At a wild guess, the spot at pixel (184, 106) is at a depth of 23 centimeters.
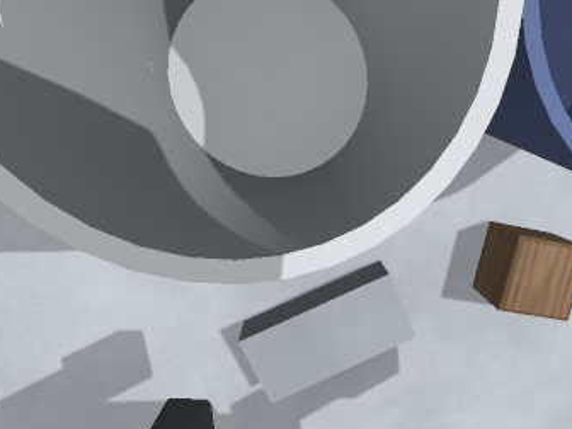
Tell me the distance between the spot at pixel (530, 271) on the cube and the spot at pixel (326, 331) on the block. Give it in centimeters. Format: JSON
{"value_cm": 6.8}
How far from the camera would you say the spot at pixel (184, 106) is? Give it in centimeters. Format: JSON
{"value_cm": 14.7}
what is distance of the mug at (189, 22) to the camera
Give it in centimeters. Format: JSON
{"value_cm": 14.3}
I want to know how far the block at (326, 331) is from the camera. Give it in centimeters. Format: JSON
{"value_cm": 14.6}
